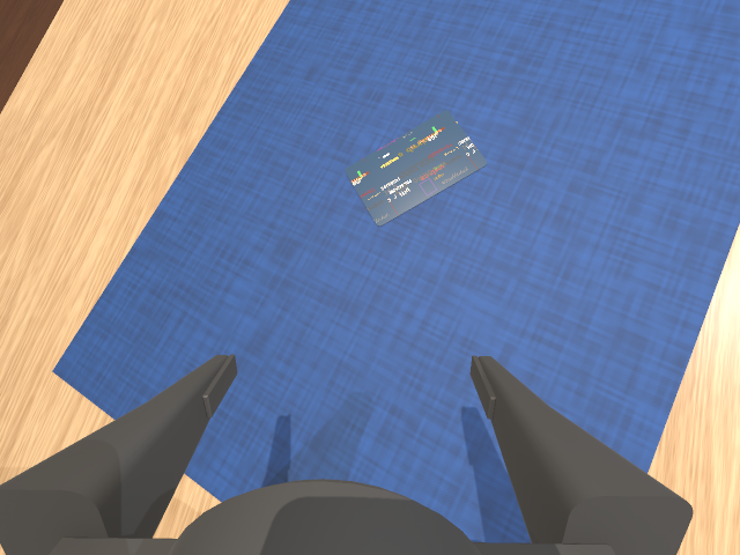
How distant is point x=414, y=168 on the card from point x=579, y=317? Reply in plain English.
I'd say 14.2 centimeters.
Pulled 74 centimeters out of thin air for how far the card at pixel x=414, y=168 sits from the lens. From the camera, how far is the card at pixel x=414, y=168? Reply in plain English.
Roughly 26.2 centimeters from the viewpoint.
